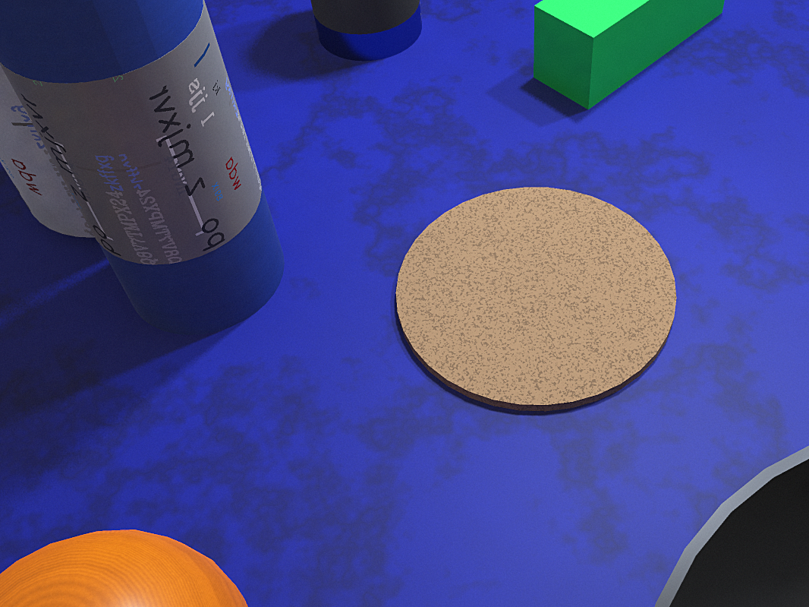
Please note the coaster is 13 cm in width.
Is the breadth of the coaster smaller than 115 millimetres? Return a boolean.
false
